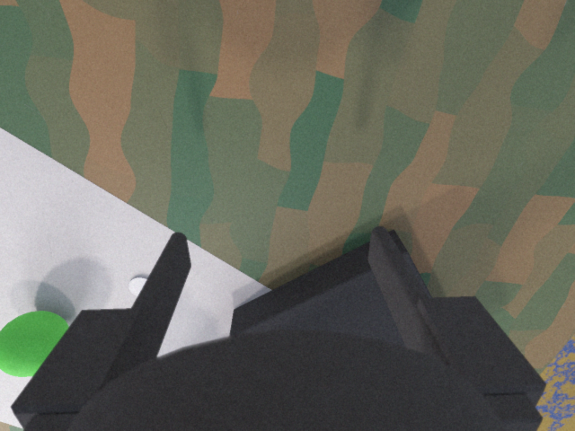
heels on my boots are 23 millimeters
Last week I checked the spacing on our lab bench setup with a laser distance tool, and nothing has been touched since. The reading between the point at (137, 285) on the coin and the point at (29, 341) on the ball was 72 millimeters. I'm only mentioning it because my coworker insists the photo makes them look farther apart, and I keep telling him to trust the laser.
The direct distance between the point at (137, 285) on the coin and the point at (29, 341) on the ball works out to 72 millimeters.
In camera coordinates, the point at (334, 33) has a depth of 164 millimeters.
